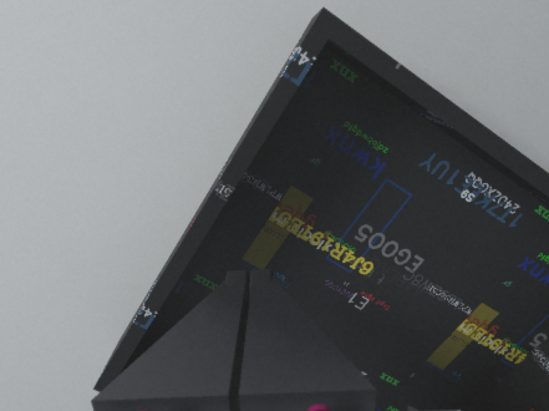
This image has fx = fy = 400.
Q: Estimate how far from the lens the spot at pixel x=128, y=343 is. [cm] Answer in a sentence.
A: The range from the camera to the spot at pixel x=128, y=343 is 16 cm.
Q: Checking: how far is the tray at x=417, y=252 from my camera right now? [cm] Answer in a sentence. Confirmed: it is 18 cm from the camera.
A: The tray at x=417, y=252 is at a depth of 18 cm.
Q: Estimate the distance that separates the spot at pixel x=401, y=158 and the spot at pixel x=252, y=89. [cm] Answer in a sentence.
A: The Euclidean distance from the spot at pixel x=401, y=158 to the spot at pixel x=252, y=89 measures 6.6 cm.
